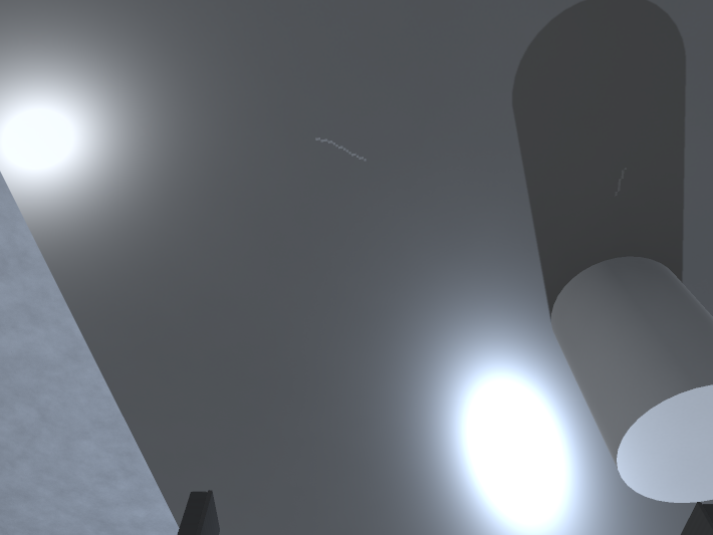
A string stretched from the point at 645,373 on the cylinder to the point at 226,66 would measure 14.4 centimeters.
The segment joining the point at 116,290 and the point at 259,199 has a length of 6.6 centimeters.
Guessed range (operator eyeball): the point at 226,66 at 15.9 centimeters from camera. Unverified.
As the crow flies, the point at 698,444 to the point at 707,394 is 1.8 centimeters.
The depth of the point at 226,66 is 16.1 centimeters.
